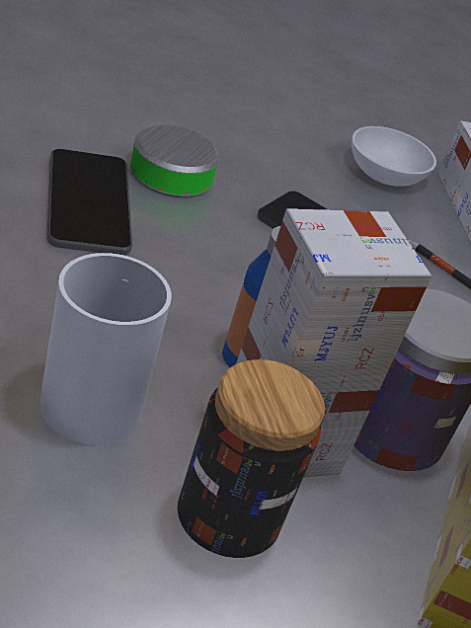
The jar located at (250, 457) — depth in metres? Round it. 0.58m
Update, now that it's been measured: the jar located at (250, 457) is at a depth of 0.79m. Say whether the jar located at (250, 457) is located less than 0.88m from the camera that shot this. Yes
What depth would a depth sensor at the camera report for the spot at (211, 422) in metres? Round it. 0.81m
